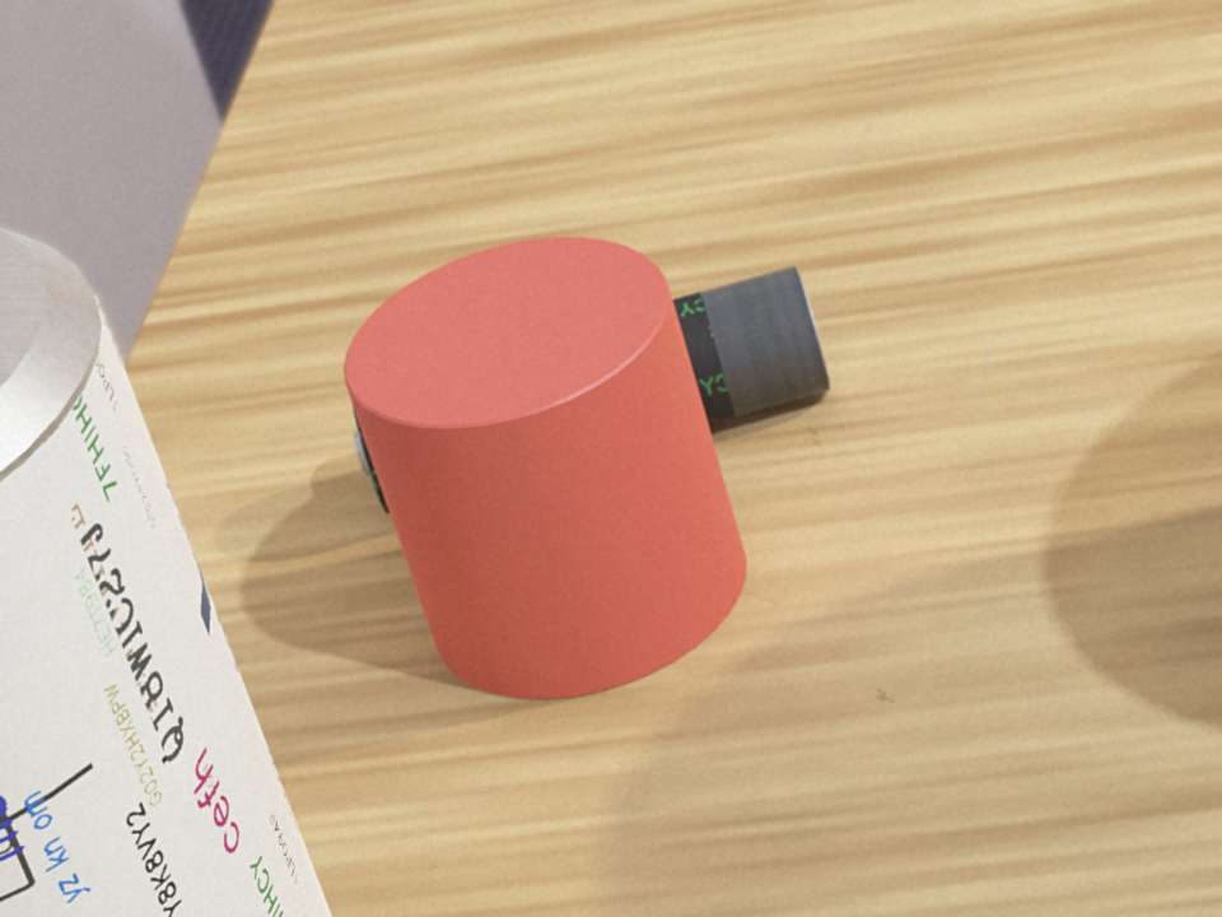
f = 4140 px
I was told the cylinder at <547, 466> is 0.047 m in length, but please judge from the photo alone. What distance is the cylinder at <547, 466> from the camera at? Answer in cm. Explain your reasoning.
True size ≈ 6.0 cm
Endpoints: (482, 251), (609, 688)
Apparent size = √((609 − 482)² + (688 − 251)²) = 455 px
Distance = focal length × true size ÷ apparent size = 4140 × 6.0 ÷ 455 = 54.6 cm
